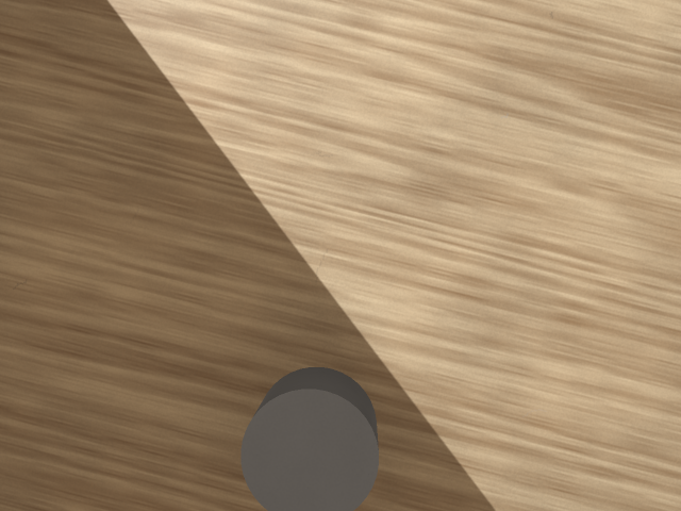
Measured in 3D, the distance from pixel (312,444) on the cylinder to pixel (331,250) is 6.9cm.
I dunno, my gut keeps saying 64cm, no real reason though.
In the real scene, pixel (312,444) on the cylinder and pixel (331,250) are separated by 6.9cm, point to point.
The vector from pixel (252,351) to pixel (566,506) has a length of 13cm.
